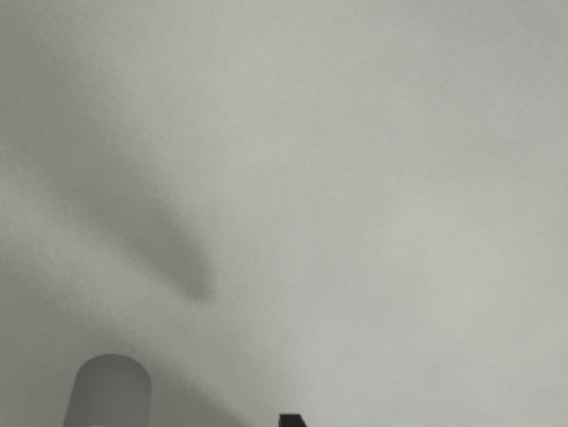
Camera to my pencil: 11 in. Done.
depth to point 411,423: 6.1 in
